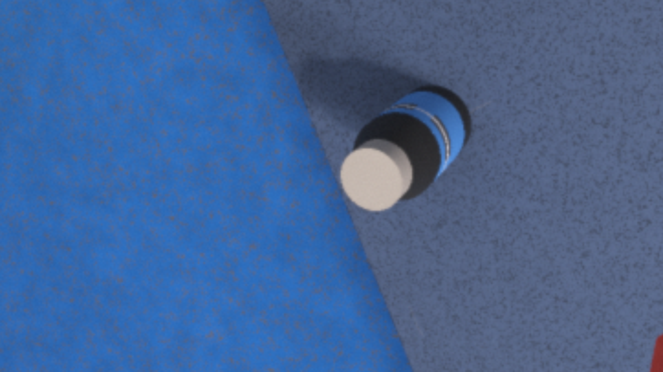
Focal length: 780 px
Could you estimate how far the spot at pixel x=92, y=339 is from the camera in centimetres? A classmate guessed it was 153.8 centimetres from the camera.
200.2
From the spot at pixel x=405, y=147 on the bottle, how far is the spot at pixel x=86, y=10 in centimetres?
143.7
